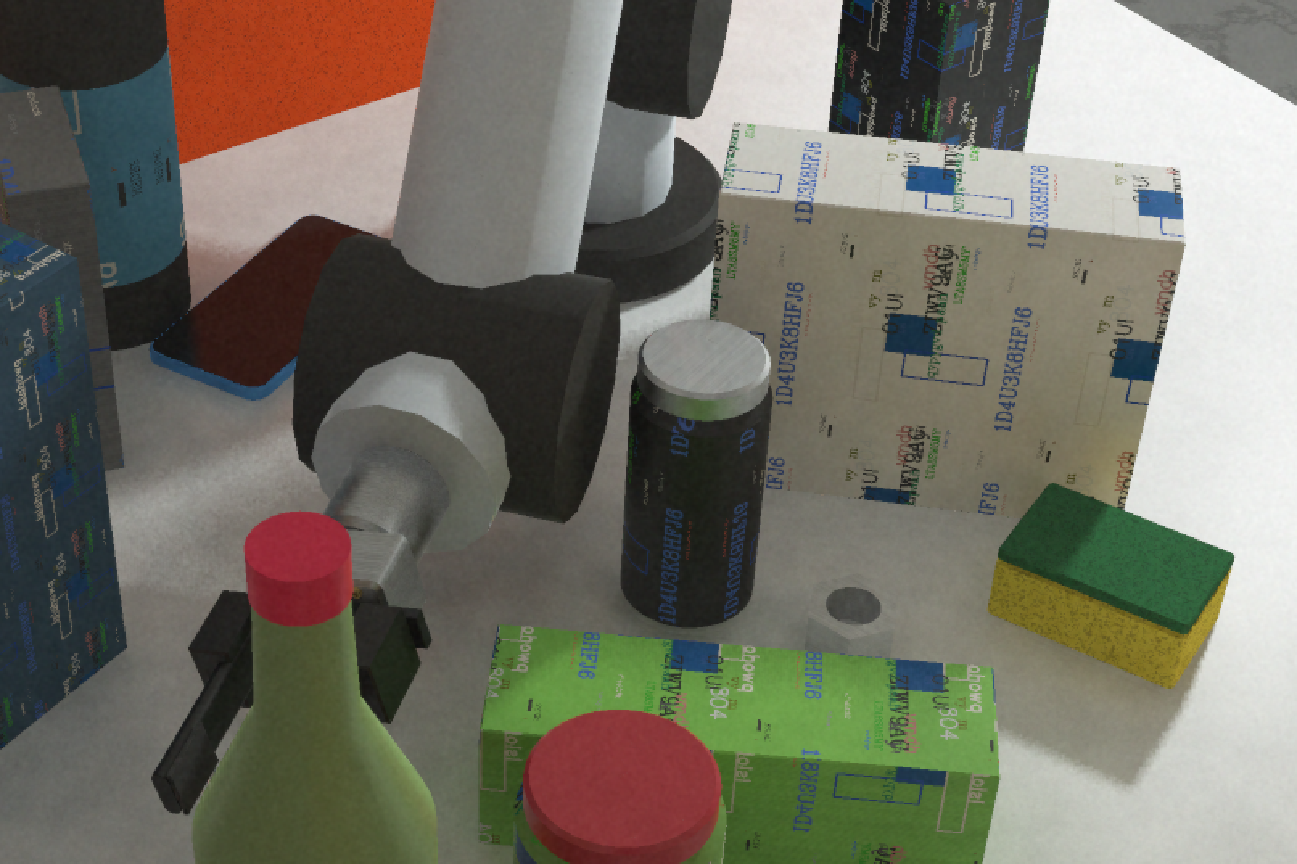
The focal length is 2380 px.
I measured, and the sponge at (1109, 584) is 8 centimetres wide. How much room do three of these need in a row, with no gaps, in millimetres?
240mm
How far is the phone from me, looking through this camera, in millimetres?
1471mm
